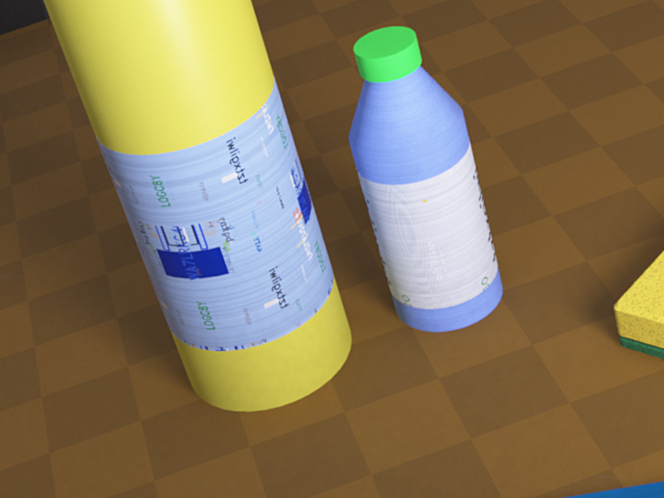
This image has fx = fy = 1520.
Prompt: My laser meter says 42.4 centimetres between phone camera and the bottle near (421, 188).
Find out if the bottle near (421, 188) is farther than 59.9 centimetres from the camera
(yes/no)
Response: No

